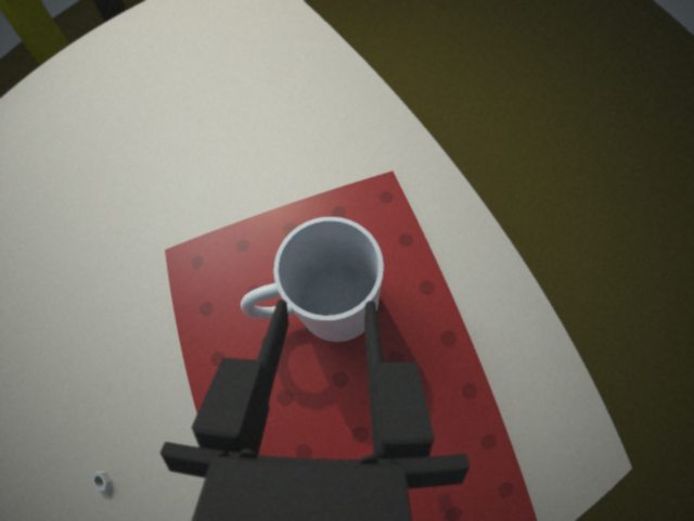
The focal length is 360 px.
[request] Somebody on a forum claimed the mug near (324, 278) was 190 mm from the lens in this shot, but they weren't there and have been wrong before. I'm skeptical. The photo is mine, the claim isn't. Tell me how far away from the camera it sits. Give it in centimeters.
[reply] 32.5cm
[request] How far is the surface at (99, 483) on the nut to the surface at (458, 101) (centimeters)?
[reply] 165.7cm
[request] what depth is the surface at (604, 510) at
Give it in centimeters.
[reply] 78.8cm
